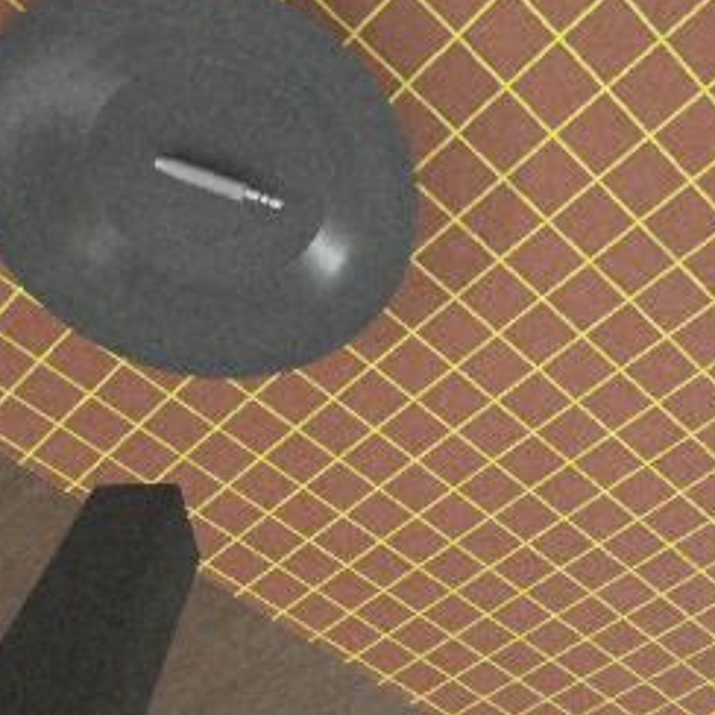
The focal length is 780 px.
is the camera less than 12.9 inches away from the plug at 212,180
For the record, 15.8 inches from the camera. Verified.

no

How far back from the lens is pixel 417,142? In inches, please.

15.4 inches

